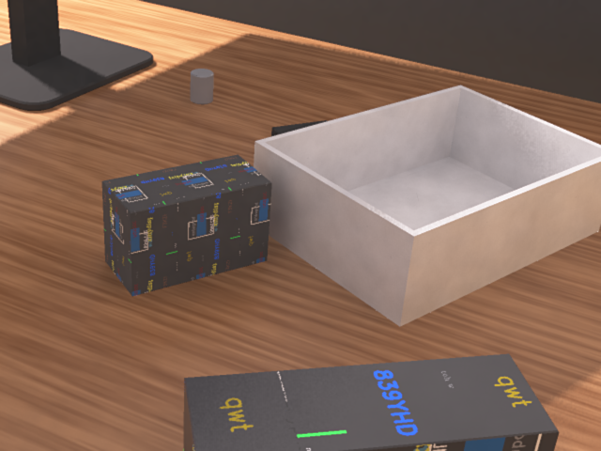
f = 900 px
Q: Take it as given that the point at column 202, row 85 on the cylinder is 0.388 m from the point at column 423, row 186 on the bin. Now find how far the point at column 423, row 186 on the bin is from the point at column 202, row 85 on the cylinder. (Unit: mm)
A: 388 millimetres
